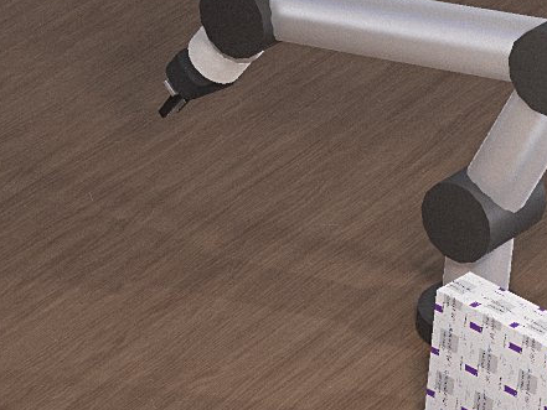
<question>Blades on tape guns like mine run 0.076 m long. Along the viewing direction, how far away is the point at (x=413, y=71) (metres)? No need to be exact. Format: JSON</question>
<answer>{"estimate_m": 4.6}</answer>
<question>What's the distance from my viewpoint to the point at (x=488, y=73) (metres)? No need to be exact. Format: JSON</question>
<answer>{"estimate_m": 3.8}</answer>
